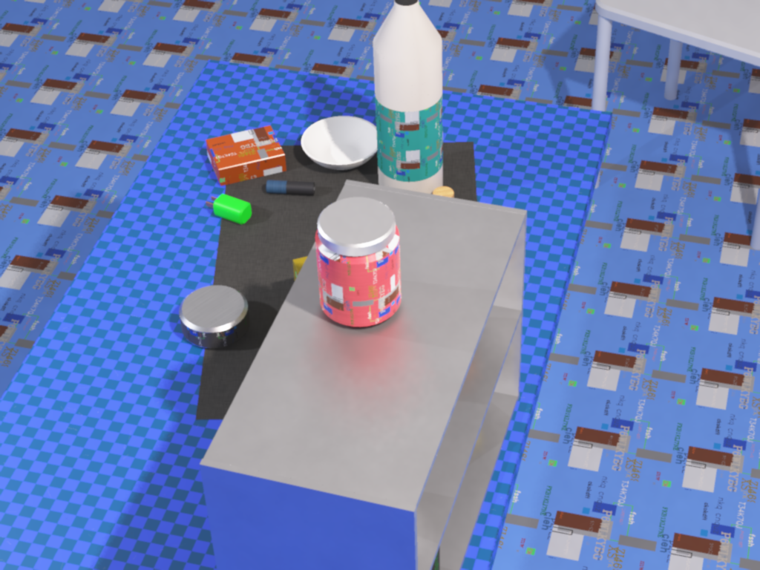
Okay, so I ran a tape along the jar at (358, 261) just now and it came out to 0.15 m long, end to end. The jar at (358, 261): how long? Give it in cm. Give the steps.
Real span = 15.0 cm, as given
There's nothing to calculate: the length is 15.0 cm.
